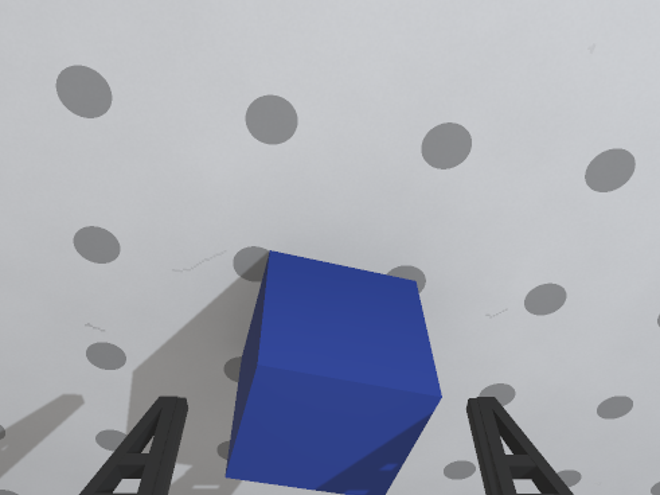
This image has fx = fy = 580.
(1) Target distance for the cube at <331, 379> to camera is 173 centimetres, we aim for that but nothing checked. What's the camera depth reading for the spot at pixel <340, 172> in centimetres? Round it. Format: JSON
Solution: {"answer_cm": 15}
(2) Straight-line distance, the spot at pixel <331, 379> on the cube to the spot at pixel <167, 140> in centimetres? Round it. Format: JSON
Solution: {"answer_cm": 7}
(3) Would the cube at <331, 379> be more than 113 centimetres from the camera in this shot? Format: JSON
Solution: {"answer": false}
